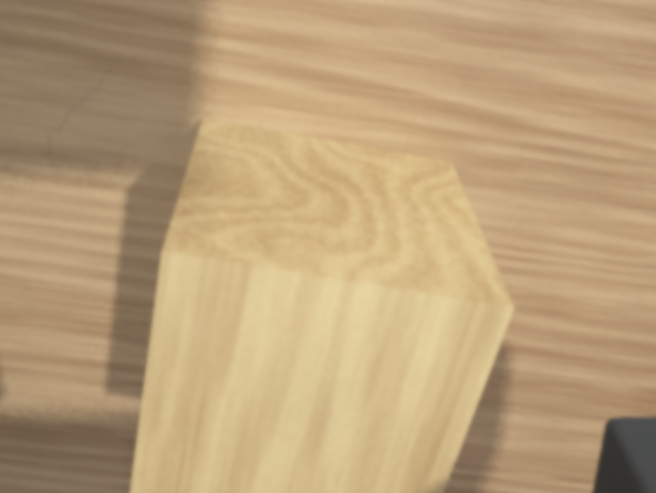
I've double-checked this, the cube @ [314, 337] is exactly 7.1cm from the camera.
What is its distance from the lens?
7.1cm

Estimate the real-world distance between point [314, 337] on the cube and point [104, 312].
Around 4.7cm

